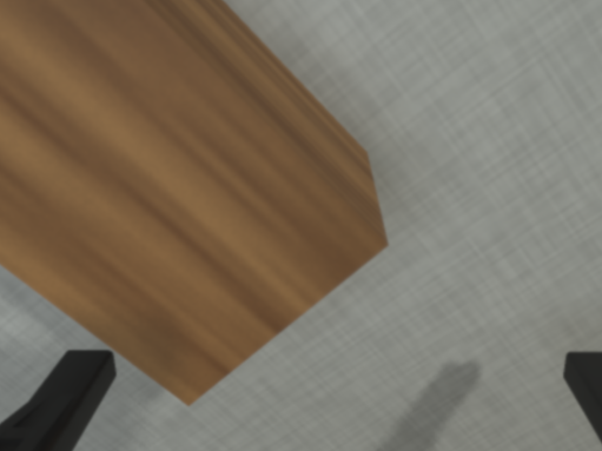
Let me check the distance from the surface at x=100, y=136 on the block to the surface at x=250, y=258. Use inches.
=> 1.3 inches or so.
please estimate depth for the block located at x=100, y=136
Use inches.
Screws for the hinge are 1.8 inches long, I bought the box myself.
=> Roughly 3.9 inches from the viewpoint.
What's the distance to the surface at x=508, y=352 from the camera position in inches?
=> Depth: 7 inches.
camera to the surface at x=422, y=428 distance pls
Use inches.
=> 7.5 inches or so.
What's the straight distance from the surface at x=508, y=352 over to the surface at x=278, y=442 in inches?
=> Roughly 3 inches.
